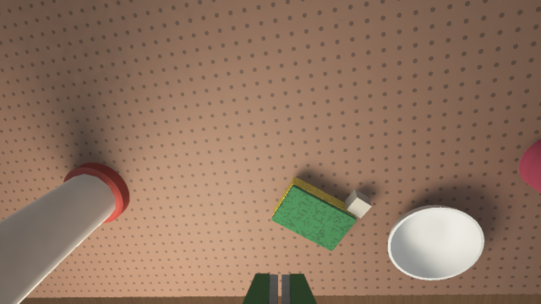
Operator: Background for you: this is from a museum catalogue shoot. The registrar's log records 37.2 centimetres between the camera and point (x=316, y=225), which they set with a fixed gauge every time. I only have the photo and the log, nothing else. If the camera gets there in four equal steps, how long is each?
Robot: That would be 9.3 centimetres.
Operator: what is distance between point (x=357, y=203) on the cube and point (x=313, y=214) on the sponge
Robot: Straight line: 5.6 centimetres.
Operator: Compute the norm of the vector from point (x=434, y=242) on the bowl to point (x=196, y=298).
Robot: I get 135.1 centimetres.
